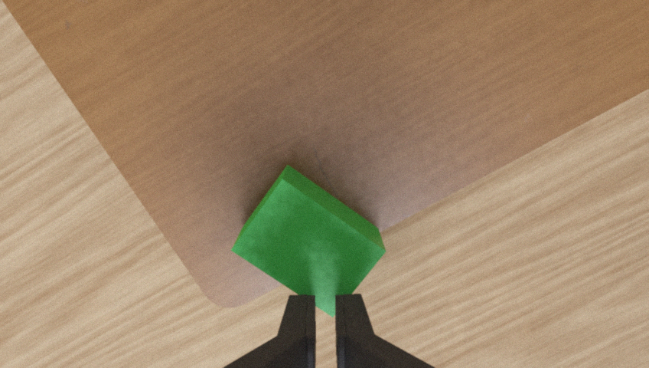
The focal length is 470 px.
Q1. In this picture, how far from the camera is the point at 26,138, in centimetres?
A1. ~17.1 cm

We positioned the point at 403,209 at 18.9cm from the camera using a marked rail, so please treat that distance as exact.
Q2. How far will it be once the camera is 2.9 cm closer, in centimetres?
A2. 16 cm

